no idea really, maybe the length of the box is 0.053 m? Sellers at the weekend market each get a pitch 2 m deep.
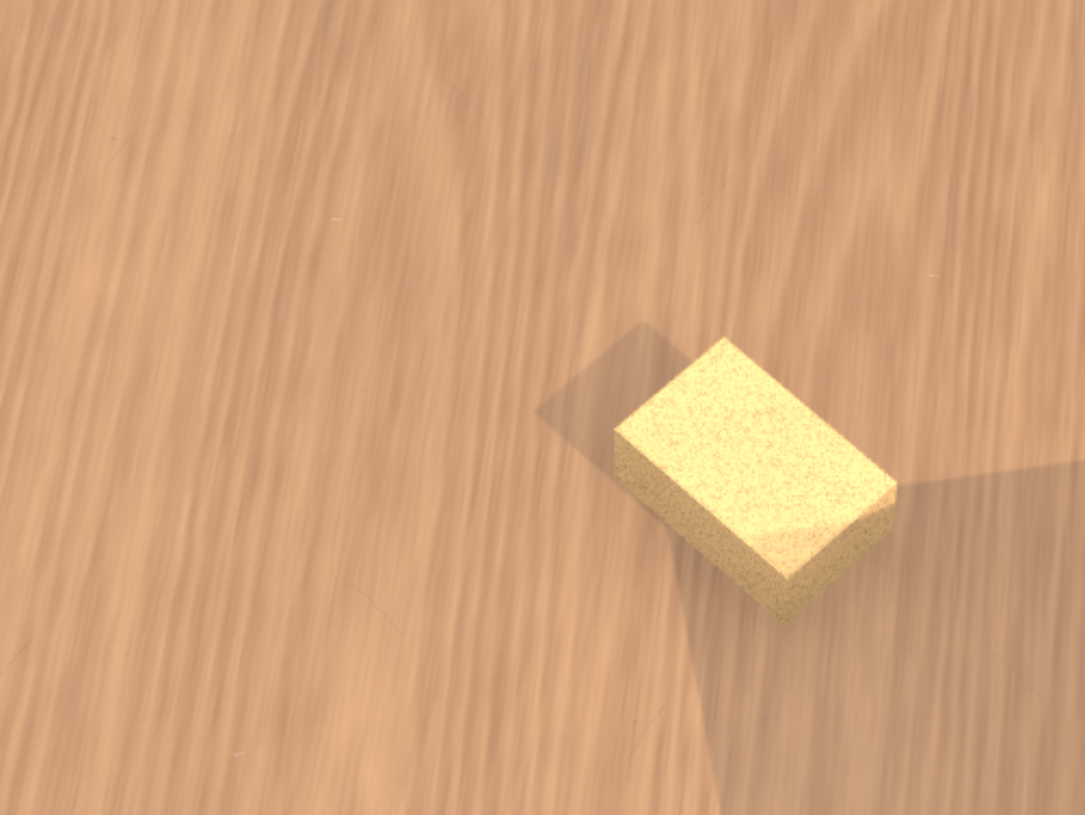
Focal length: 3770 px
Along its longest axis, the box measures 0.078 m.
